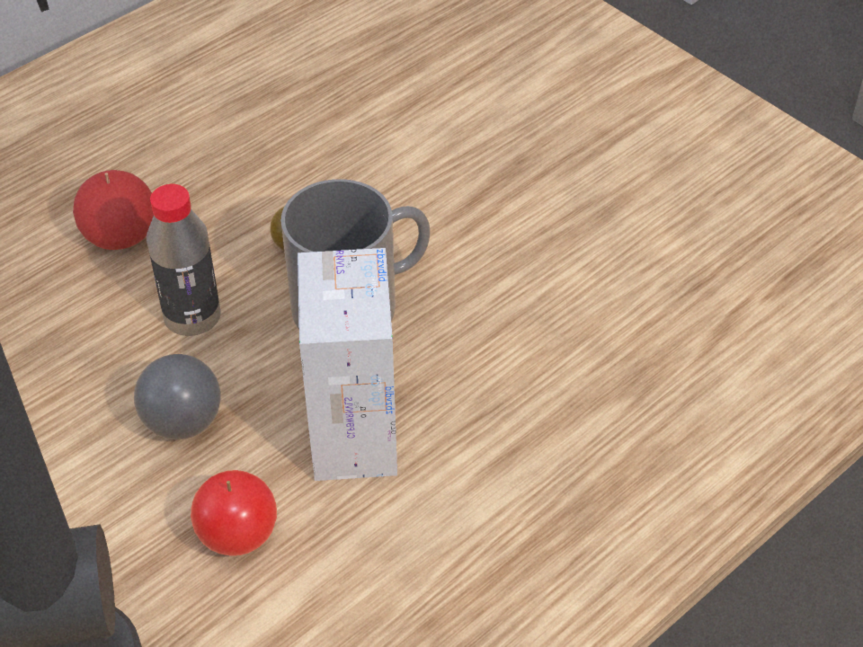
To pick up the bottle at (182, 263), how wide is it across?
47 mm
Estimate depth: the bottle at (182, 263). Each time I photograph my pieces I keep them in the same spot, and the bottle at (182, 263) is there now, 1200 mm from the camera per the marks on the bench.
1200 mm
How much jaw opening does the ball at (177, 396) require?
67 mm
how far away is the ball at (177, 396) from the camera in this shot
1145 mm
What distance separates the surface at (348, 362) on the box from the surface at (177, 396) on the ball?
165 mm
